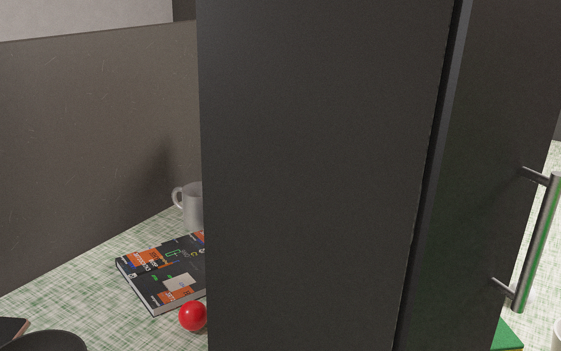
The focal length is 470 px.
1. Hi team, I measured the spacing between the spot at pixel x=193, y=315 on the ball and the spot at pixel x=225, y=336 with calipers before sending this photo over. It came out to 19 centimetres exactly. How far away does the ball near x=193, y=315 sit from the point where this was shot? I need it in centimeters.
73.9
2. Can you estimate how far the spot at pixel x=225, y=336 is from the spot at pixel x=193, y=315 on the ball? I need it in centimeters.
19
